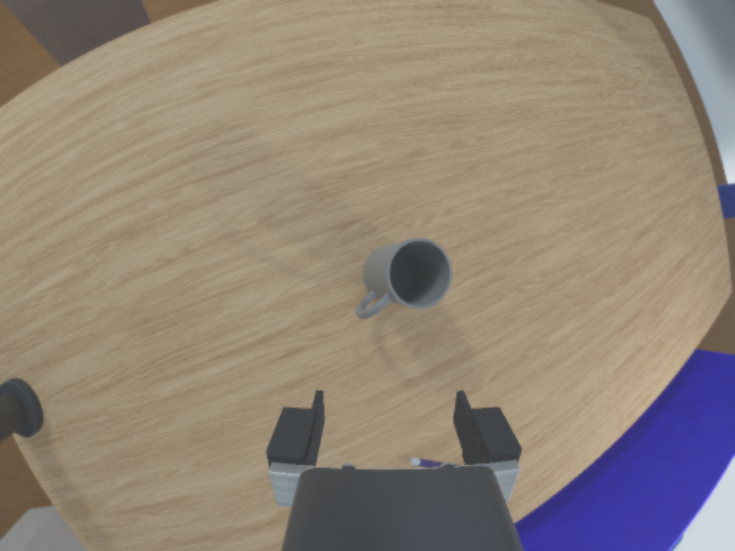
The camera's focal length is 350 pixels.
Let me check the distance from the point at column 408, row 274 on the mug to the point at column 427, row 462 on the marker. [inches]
roughly 11in
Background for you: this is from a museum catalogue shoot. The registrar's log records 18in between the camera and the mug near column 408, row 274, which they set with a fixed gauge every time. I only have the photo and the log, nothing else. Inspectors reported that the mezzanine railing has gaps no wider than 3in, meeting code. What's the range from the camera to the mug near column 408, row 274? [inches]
18in, going by the figure you gave.
